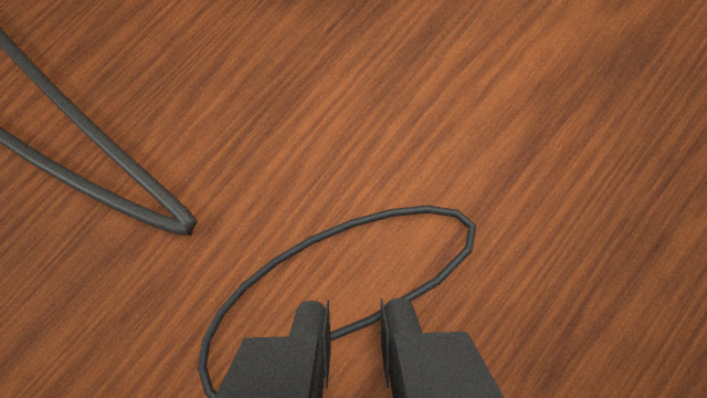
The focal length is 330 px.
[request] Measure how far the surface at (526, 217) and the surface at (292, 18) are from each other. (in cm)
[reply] 15.5 cm.
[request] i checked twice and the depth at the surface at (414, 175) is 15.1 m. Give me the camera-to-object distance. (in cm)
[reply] I think there's been a mix-up: it looks like 15.1 cm, not 15.1 m.
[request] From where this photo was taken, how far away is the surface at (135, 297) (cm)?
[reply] 14.9 cm.
